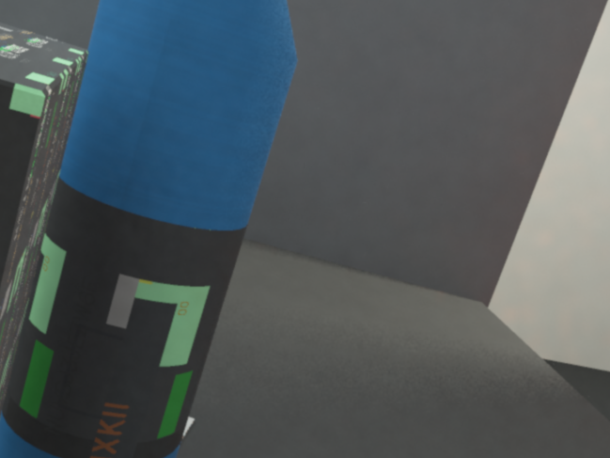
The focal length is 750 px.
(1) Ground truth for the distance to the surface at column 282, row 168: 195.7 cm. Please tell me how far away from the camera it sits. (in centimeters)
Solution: 195.7
